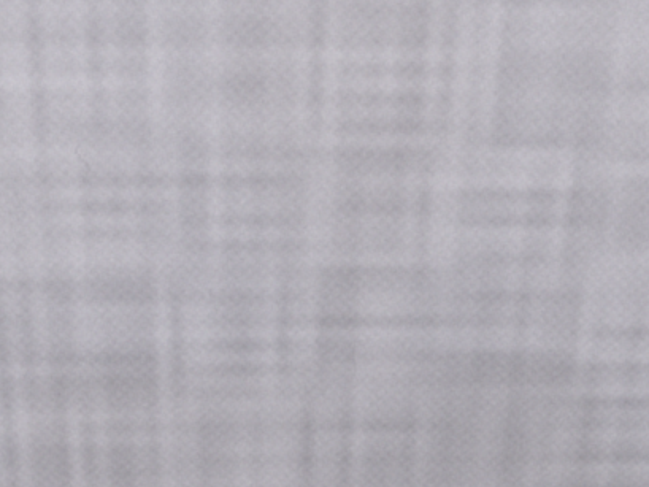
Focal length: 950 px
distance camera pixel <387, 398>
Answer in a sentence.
In camera coordinates, pixel <387, 398> has a depth of 13.2 centimetres.
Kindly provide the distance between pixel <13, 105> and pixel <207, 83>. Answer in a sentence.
Going straight from pixel <13, 105> to pixel <207, 83> covers 2.4 centimetres.
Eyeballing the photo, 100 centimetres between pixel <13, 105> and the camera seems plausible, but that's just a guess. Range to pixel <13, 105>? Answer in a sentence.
The z-distance from the camera to pixel <13, 105> is 11.4 centimetres.
